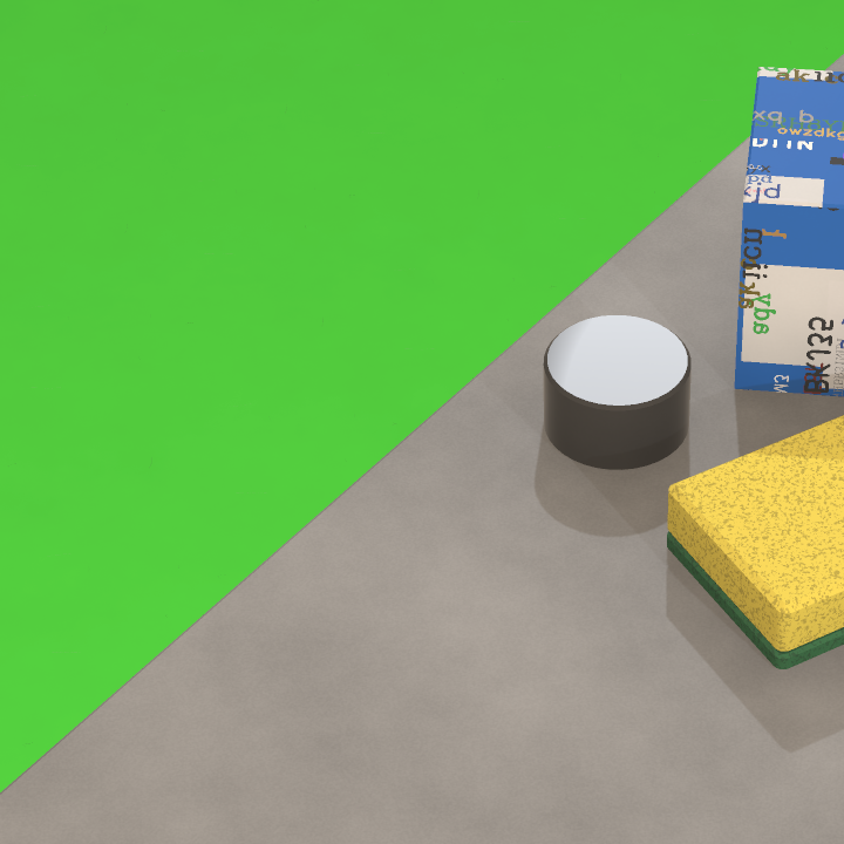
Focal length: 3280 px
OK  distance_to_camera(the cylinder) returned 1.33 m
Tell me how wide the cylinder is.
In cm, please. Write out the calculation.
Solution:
Depth = 133.0 cm (your figure)
Edges: (544, 392), (689, 392)
Size in pixels = 689 − 544 = 145 px
Physical size = depth × size in pixels ÷ focal length = 133.0 × 145 ÷ 3280 = 5.9 cm
